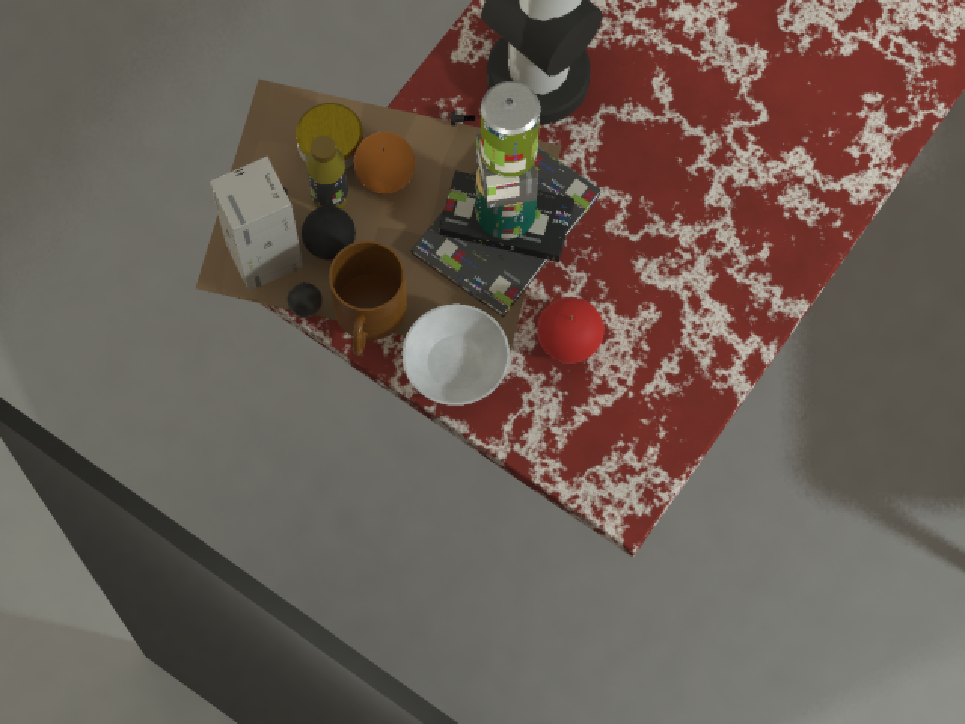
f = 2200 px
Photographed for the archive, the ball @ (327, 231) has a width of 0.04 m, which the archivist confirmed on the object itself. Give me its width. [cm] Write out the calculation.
True span = 4.0 cm (your figure)
Answer: 4.0 cm
